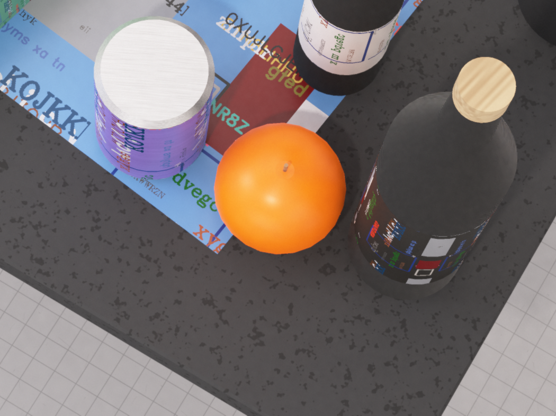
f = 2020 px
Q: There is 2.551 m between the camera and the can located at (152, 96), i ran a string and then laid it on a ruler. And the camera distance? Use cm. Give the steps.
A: Depth ≈ 255.1 cm, as given
There's nothing to calculate: the depth is 255.1 cm.
